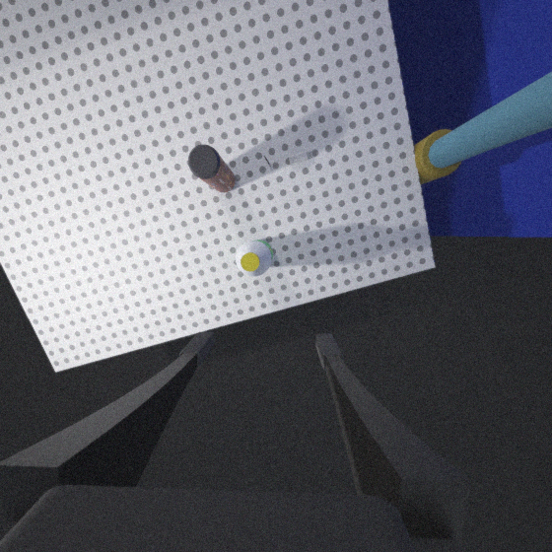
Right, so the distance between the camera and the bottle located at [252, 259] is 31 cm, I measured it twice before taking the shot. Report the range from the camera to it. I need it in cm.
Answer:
31 centimetres
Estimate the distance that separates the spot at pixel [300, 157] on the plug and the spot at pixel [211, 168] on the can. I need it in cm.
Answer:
17.6 centimetres
